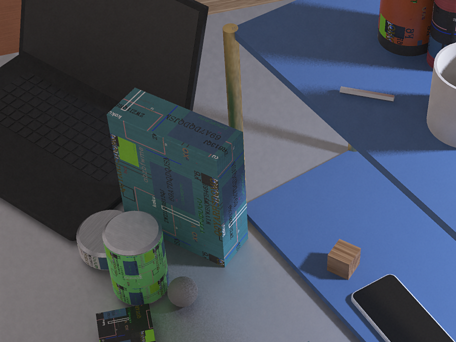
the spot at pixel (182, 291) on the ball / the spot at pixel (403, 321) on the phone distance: 284 millimetres.
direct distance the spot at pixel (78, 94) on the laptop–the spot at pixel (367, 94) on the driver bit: 638 millimetres.
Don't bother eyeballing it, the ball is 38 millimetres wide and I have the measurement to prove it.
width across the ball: 38 millimetres.
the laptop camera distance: 1545 millimetres.
